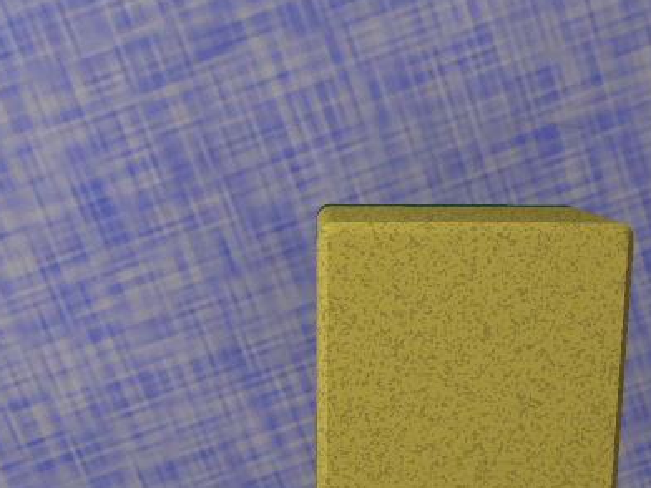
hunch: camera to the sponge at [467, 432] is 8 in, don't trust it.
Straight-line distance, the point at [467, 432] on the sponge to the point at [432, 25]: 4 in.
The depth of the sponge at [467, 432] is 7 in.
